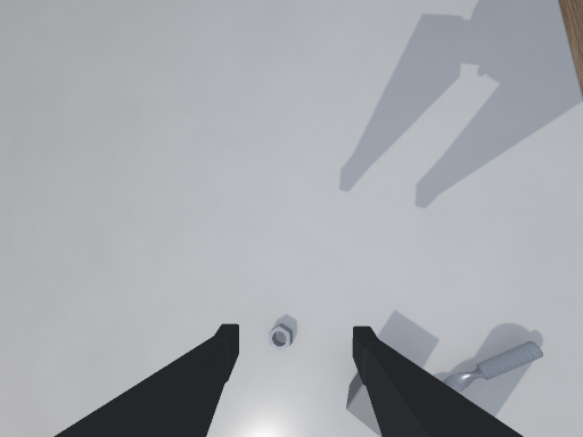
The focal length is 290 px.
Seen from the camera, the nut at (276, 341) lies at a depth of 217 millimetres.
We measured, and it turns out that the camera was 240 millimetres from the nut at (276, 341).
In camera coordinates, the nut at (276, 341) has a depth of 240 millimetres.
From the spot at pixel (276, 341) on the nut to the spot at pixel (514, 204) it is 210 millimetres.
